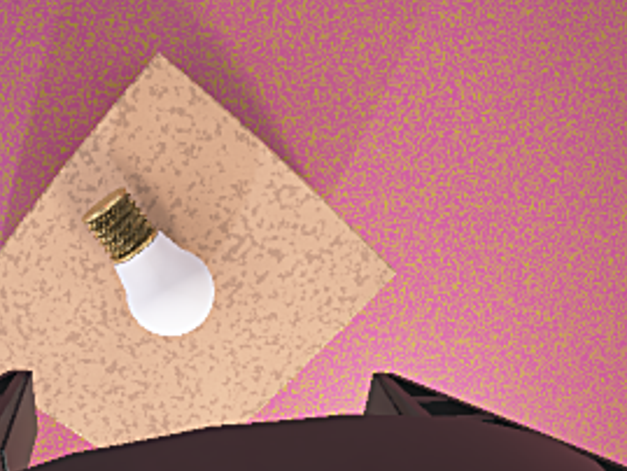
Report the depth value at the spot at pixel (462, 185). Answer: 313 mm
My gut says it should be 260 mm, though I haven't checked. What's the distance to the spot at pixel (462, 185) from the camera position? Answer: 313 mm
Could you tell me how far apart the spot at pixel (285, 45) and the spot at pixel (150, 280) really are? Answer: 153 mm
